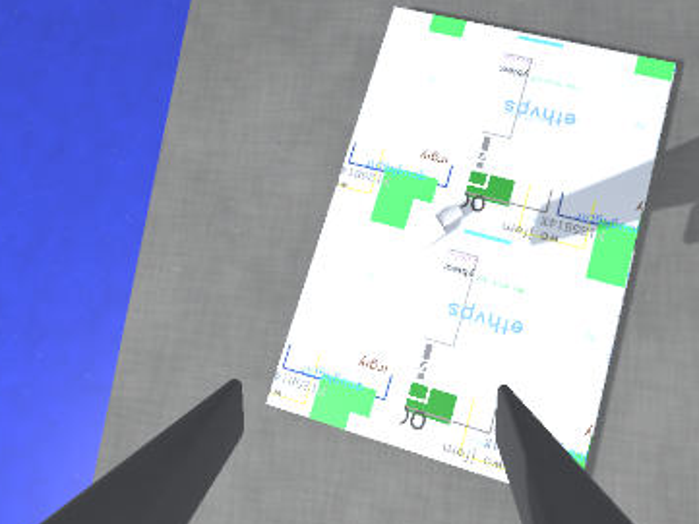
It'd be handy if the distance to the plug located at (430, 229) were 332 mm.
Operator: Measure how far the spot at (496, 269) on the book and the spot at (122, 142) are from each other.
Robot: 1162 mm
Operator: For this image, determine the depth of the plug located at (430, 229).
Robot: 242 mm
